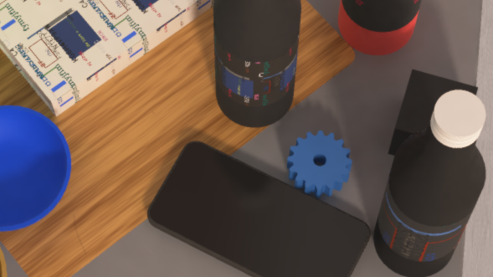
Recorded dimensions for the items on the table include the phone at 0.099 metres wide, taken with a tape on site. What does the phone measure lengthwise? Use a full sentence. The longest visible dimension of the phone is 0.206 metres.
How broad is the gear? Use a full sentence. Edge to edge, the gear spans 0.062 metres.
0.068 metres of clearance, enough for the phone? no
